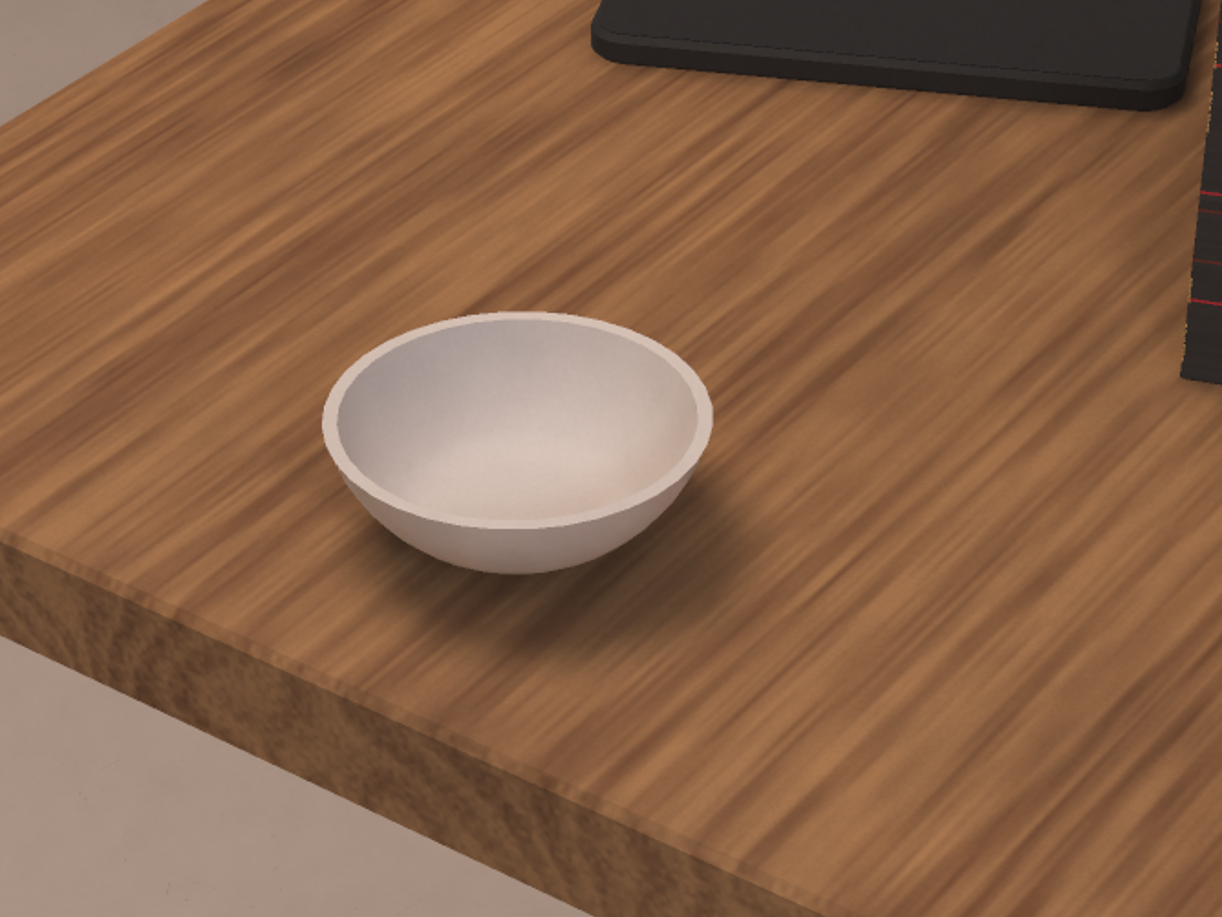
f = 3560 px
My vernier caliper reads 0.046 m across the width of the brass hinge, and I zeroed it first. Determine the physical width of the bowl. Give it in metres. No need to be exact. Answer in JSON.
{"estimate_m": 0.08}
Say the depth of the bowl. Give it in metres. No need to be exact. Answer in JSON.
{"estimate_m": 0.74}
